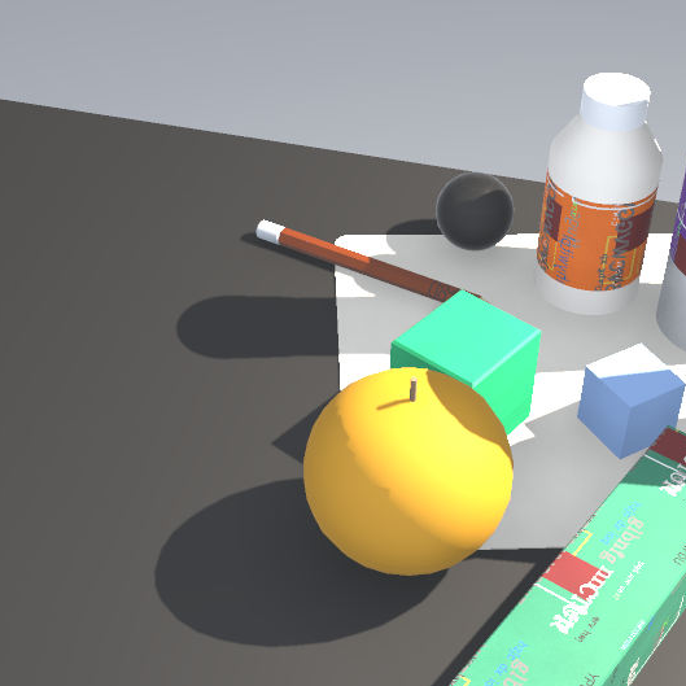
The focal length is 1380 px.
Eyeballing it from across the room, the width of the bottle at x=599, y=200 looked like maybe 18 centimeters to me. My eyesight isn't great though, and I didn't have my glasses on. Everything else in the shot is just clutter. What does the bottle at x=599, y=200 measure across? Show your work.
Depth ≈ 64.4 cm
Edge pixels: (544, 185), (654, 201)
Size in pixels = sqrt((654 - 544)^2 + (201 - 185)^2) = 111 px
True size = depth * size in pixels / focal length = 64.4 * 111 / 1380 = 5.2 cm
